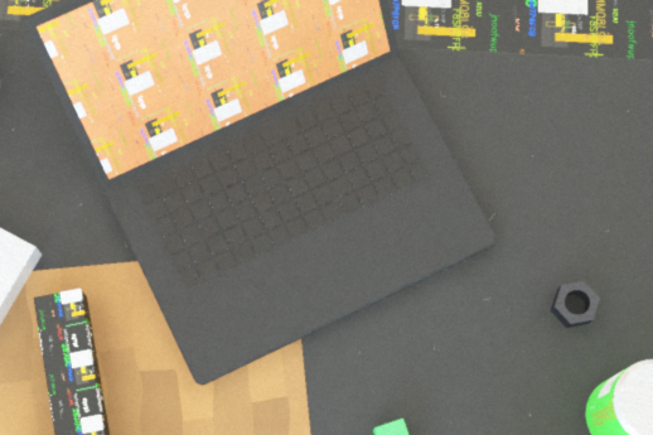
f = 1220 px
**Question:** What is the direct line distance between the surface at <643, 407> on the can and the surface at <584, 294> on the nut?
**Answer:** 6.1 in.

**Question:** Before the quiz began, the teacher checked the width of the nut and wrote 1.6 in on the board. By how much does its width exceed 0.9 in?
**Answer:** 0.7 in.

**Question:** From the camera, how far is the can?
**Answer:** 38 in.

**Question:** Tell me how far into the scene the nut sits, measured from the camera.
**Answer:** 42.3 in.

